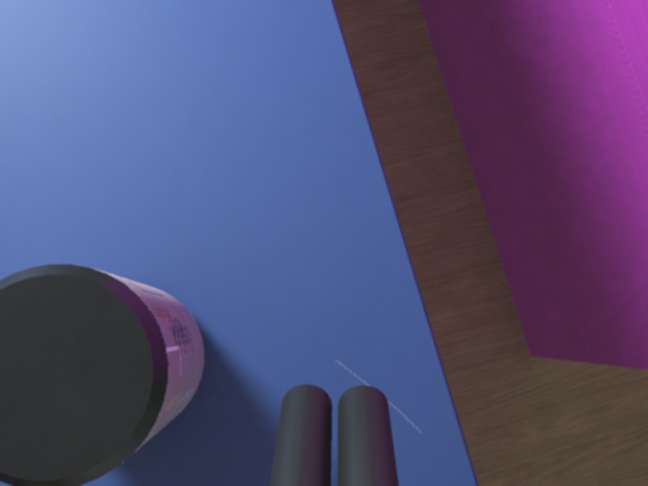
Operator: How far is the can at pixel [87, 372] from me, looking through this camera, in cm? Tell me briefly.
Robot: About 19.7 cm from the camera.
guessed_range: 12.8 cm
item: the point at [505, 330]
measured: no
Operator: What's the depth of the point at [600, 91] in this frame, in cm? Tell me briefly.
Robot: 70.4 cm from the camera.
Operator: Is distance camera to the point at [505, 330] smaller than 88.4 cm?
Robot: nope
